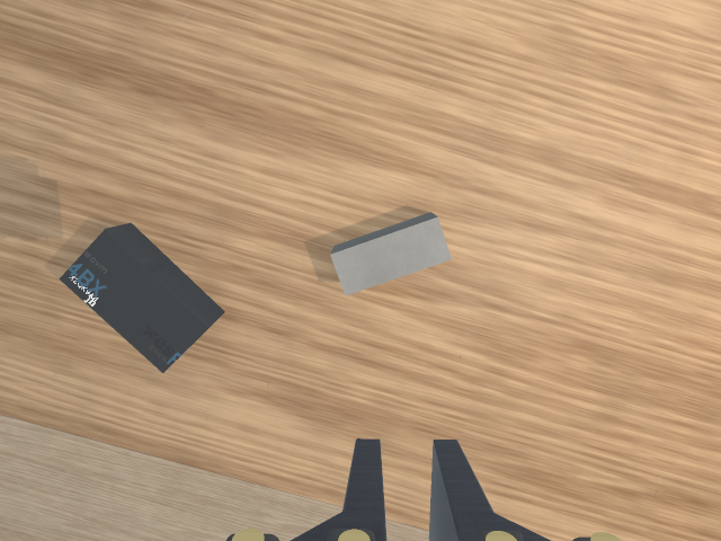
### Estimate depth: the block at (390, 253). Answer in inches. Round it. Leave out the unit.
14

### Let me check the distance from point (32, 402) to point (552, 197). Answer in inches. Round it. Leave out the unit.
18

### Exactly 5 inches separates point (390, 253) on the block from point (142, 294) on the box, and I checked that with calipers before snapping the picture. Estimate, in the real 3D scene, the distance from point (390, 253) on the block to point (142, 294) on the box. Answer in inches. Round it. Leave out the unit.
5

